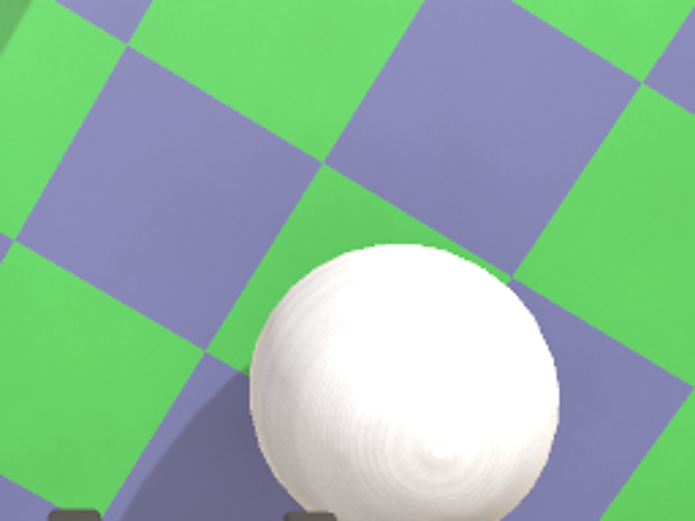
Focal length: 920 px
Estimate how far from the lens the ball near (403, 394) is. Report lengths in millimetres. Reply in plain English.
The depth is 183 millimeters.
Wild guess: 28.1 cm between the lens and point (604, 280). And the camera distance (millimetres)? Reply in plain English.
Maybe 256 millimeters.
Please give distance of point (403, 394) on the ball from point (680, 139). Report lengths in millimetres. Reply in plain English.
It's about 115 millimeters.
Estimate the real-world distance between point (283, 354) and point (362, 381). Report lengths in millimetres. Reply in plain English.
Around 20 millimeters, point to point.
